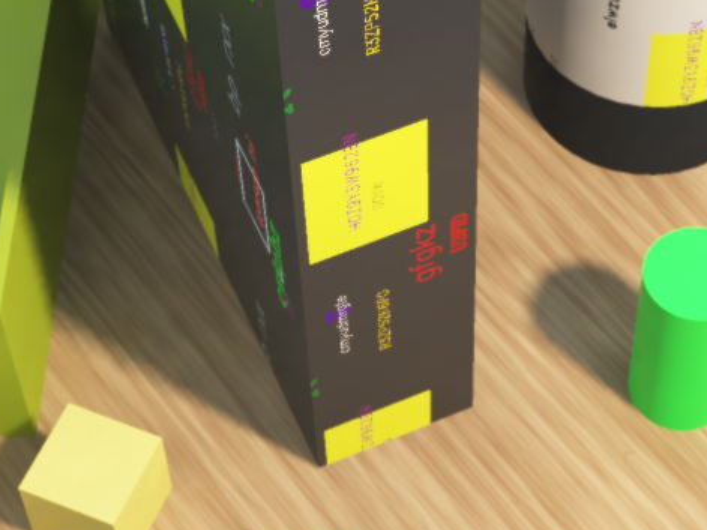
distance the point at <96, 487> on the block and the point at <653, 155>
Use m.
Estimated: 0.228 meters.
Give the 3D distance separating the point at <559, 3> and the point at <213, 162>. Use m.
About 0.127 meters, straight-line.
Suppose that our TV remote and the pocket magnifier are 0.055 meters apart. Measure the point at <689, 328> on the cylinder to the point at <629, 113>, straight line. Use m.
Straight line: 0.108 meters.
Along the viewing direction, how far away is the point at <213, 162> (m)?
0.724 meters or so.
